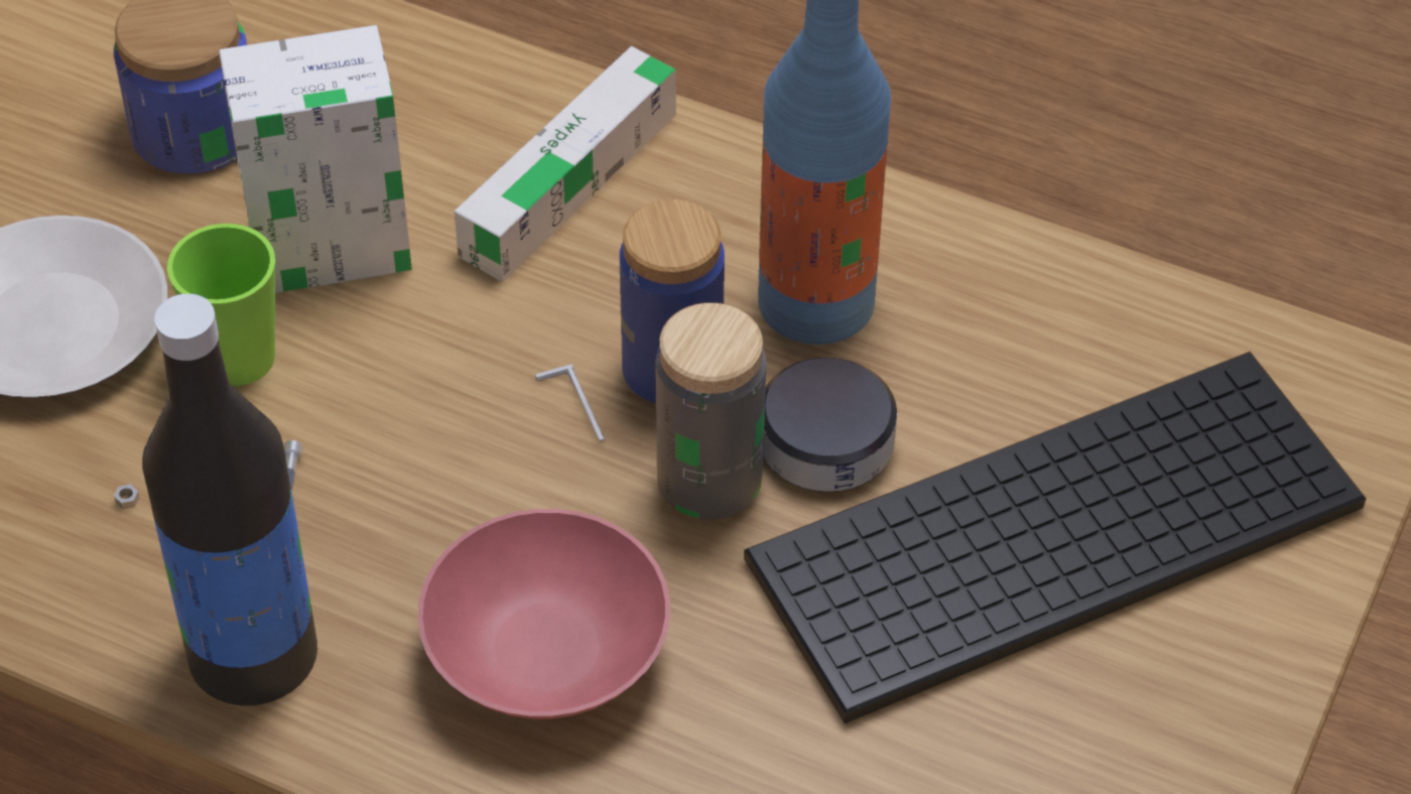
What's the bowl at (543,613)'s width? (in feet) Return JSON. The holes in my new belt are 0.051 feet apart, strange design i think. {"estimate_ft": 0.5}
